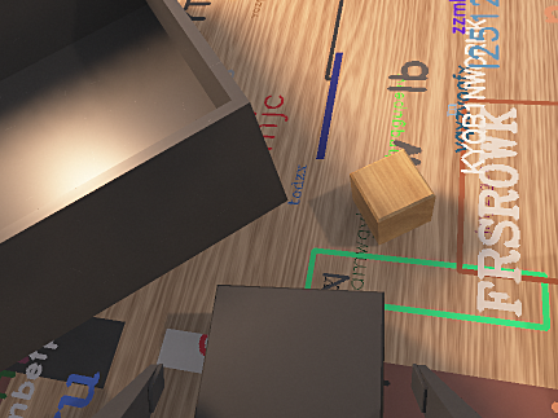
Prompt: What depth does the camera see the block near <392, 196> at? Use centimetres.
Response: 21.7 cm

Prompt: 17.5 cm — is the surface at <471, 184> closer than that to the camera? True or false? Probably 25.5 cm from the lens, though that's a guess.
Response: False

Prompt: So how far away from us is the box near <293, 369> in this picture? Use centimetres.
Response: 17.7 cm

